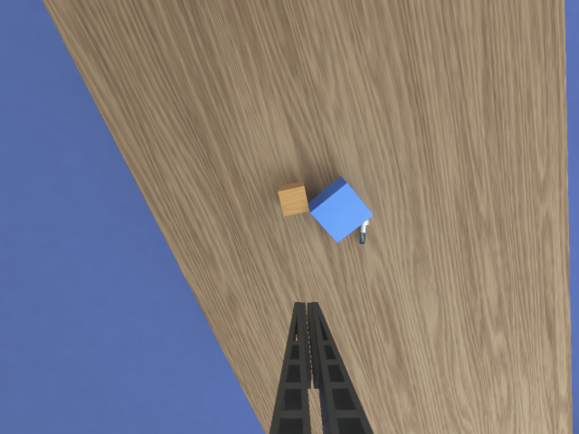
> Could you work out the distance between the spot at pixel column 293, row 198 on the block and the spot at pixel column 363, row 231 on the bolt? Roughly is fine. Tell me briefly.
Around 11 cm.
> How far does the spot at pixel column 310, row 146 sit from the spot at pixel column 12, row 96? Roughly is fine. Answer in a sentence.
It's about 135 cm.
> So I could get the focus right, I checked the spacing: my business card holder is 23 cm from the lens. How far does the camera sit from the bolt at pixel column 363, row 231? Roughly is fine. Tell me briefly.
36 cm from the camera.
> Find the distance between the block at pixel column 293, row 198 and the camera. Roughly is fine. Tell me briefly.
33 cm, roughly.
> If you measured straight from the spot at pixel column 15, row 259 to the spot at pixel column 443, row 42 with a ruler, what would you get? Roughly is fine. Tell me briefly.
178 cm
